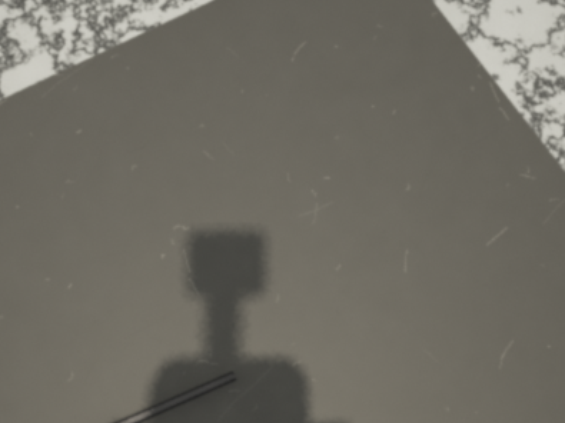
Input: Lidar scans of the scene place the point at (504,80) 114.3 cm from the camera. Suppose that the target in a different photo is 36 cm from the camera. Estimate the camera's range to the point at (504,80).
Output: 114.3 cm
